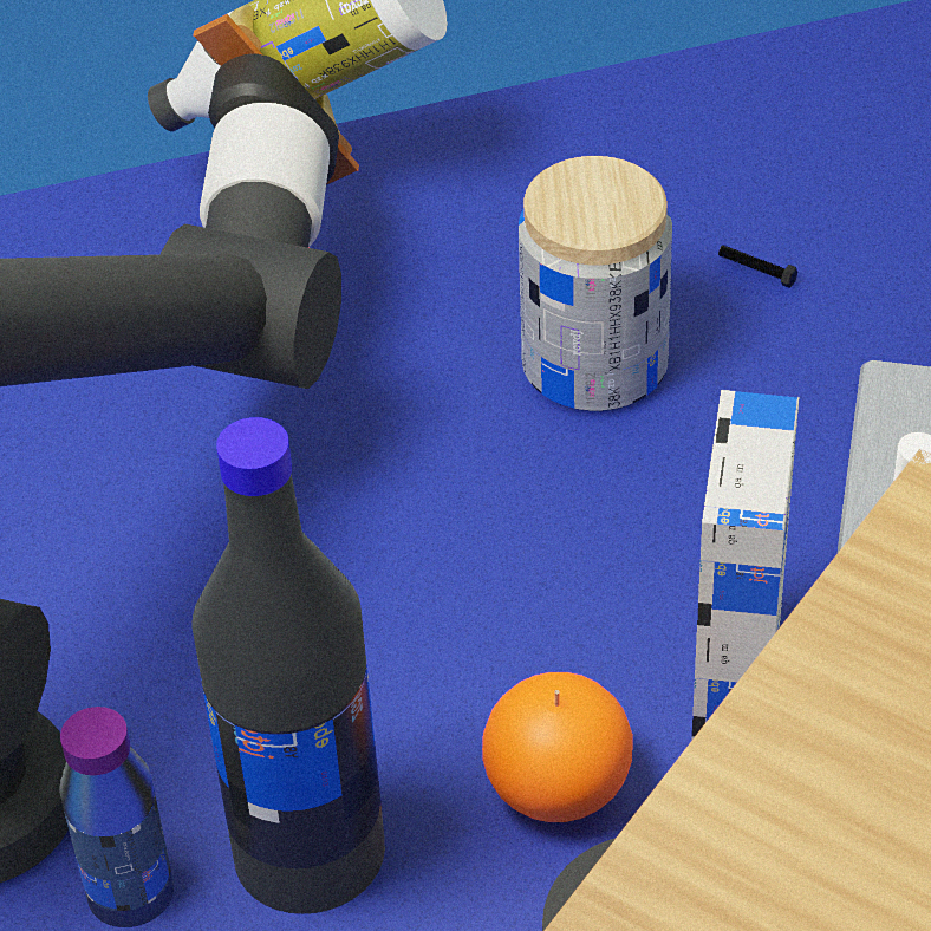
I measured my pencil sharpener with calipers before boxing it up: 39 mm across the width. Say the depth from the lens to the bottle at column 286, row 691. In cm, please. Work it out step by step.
Physical size ≈ 7.4 cm
Opposite edges: (201, 679), (364, 651)
Size in the image = sqrt((364 - 201)^2 + (679 - 651)^2) = 165 px
Focal length ≈ 2550 px
Depth = focal length * physical size / size in the image = 2550 * 7.4 / 165 = 114.4 cm
